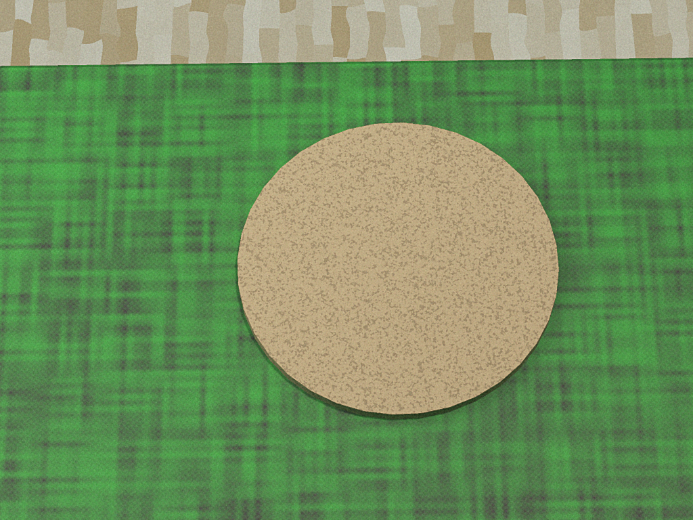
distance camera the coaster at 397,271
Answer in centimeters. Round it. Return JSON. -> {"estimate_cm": 67}
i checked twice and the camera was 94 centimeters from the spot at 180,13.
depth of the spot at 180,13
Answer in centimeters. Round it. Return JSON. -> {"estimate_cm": 94}
